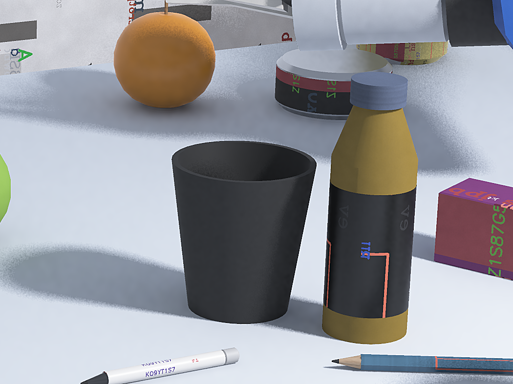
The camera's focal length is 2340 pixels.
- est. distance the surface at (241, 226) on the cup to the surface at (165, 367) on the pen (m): 0.1
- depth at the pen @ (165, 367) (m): 1.2
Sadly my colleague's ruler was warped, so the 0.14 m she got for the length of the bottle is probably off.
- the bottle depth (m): 1.24
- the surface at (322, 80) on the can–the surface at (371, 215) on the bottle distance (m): 0.45
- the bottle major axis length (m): 0.15
